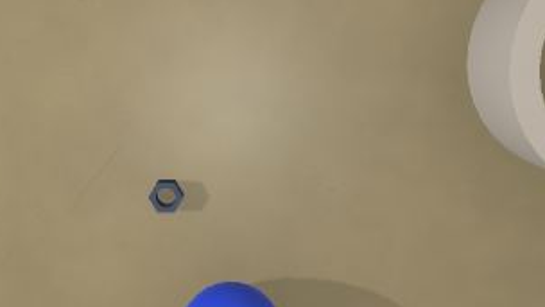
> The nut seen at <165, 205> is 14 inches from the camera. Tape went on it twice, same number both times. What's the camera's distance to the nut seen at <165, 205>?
14 inches
